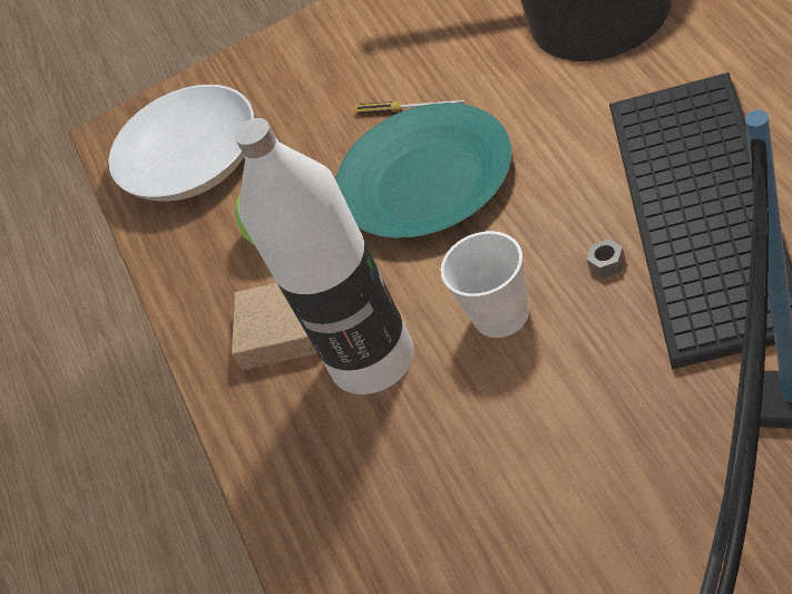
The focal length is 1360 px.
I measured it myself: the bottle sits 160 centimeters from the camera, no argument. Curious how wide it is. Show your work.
Depth ≈ 160.0 cm (your figure)
Edge pixels: (274, 278), (358, 231)
Size in pixels = √((358 - 274)² + (278 - 231)²) = 96 px
Real size = depth × size in pixels / focal length = 160.0 × 96 / 1360 = 11.3 cm
